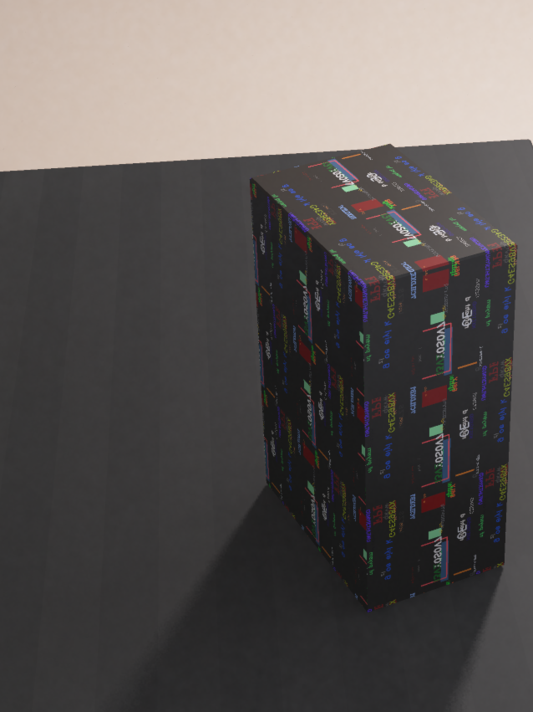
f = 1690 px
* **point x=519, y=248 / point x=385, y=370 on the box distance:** 34.1 centimetres
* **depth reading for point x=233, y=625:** 71.1 centimetres
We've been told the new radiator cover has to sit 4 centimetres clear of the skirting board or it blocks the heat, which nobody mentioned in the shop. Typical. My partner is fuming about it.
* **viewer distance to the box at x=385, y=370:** 65.1 centimetres
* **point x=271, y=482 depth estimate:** 78.5 centimetres
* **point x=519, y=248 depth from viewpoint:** 97 centimetres
